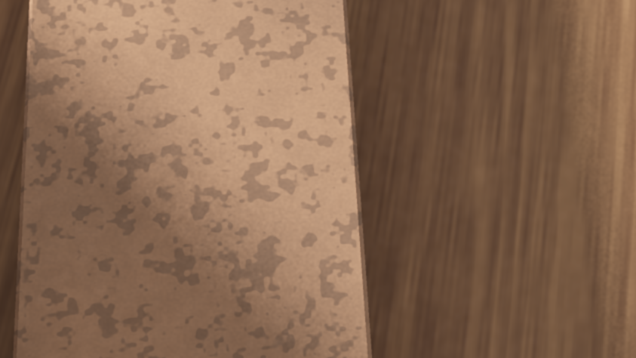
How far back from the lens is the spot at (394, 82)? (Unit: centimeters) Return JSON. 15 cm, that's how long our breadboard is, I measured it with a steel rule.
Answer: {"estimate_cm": 40}
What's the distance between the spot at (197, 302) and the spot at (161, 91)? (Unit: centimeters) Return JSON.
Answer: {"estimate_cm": 5}
